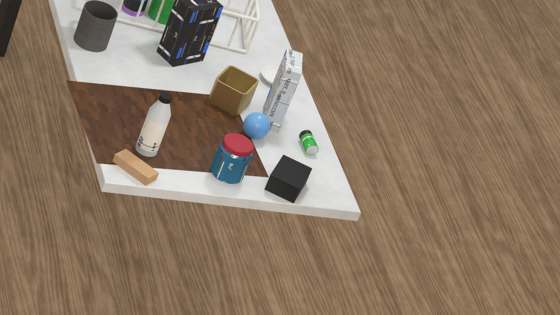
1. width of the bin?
Just about 0.3 feet.
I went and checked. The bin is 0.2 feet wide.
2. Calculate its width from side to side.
The answer is 0.2 feet.
